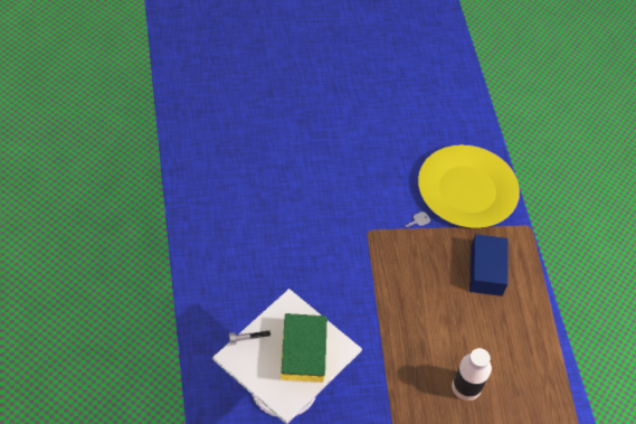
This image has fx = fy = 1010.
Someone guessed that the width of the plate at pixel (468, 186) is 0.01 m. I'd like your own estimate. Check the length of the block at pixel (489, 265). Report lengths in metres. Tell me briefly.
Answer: around 0.1 m
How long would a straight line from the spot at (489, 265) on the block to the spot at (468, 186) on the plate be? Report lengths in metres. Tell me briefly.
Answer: About 0.2 m.
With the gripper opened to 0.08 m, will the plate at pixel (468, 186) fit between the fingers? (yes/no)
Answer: no
